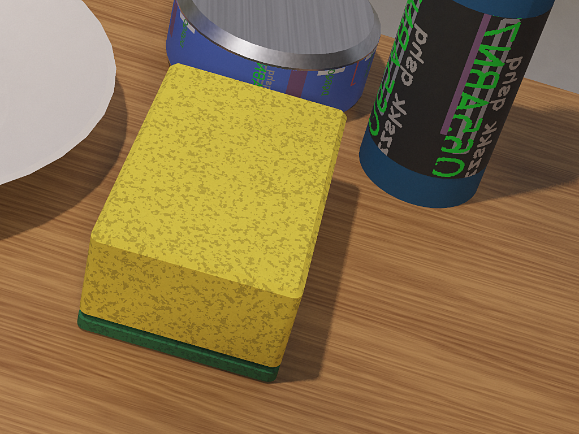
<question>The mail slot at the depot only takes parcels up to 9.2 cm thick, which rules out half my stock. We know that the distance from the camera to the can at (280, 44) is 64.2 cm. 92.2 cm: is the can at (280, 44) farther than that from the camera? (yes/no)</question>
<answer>No</answer>
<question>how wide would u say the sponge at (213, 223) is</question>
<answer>8.6 cm</answer>
